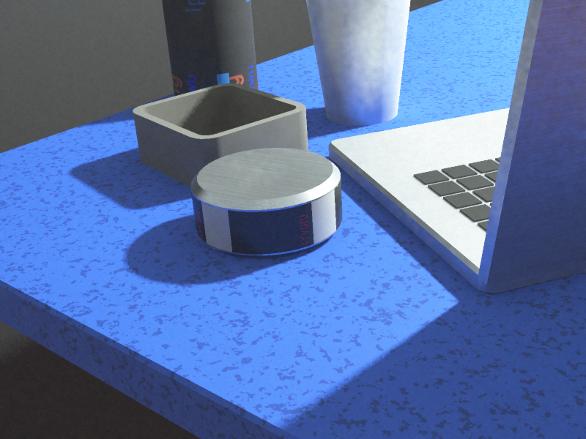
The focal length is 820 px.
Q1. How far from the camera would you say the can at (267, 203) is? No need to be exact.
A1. about 43 cm

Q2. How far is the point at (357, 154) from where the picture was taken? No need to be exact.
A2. about 54 cm

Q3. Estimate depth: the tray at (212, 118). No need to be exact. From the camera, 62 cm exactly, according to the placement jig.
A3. 62 cm

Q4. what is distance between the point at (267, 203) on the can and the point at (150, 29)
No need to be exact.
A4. about 70 cm

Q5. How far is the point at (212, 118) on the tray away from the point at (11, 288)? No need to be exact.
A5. about 24 cm

